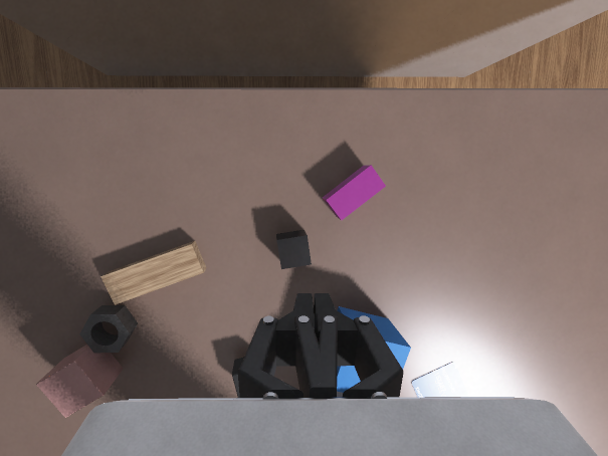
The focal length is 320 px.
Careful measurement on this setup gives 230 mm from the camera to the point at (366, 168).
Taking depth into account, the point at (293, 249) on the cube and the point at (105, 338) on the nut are 159 mm apart.
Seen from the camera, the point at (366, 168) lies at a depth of 230 mm.
